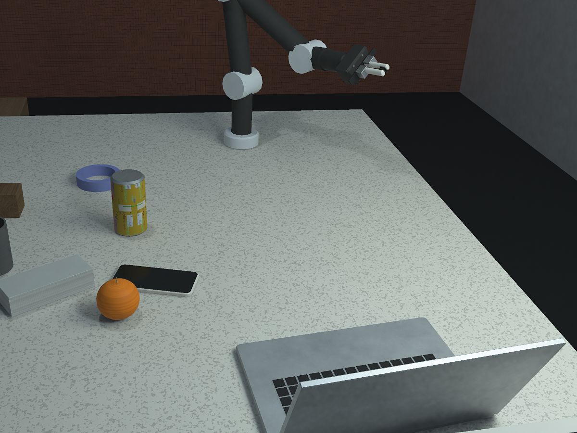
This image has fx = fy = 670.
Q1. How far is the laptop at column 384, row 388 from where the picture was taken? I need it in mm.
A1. 770 mm.

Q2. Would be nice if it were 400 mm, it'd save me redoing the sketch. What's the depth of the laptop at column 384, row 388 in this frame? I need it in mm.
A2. 770 mm.

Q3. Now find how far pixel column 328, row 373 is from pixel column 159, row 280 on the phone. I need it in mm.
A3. 373 mm.

